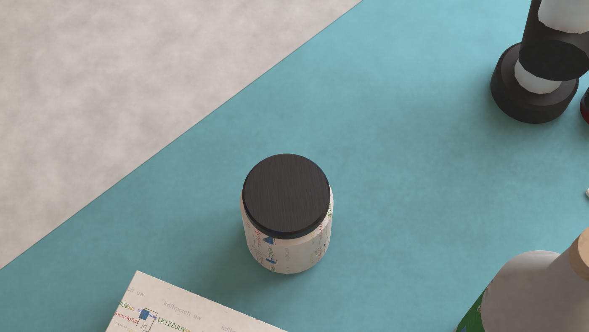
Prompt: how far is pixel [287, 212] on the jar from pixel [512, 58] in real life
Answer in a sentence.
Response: The distance from pixel [287, 212] on the jar to pixel [512, 58] is 308 millimetres.

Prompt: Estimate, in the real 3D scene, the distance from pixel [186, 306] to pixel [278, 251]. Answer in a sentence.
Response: A straight line from pixel [186, 306] to pixel [278, 251] would be 92 millimetres long.

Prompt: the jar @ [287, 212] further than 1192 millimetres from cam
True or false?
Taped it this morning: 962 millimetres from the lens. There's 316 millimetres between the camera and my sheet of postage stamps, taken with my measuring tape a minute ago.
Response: False.

